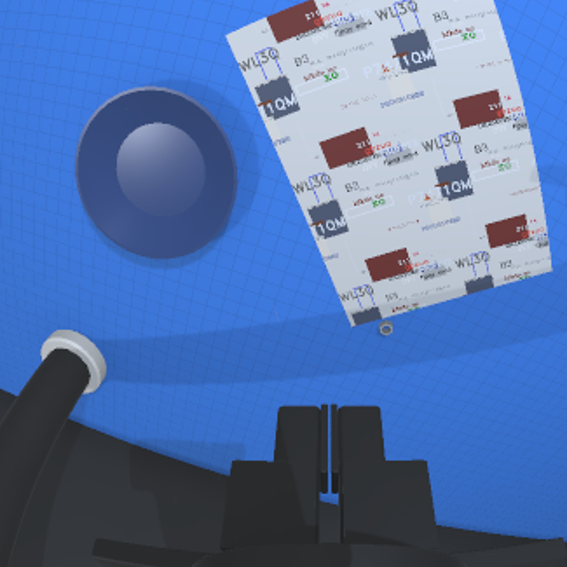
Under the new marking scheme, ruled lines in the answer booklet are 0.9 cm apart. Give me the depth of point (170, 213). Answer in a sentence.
Point (170, 213) sits 39.8 cm from the camera.
